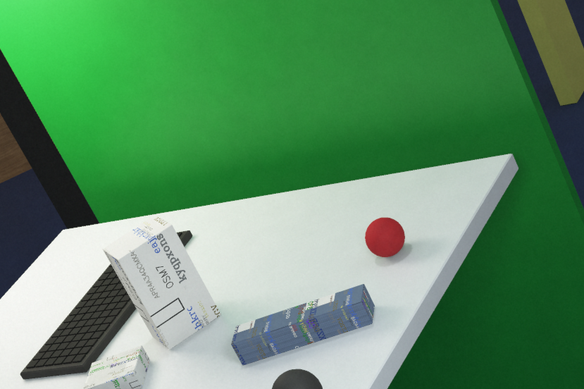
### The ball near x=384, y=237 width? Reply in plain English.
Looks like 0.06 meters.

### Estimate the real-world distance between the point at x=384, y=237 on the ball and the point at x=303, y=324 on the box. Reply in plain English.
It's about 0.19 meters.

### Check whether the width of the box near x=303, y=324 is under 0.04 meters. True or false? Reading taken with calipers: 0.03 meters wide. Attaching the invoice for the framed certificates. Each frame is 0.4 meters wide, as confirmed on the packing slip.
true

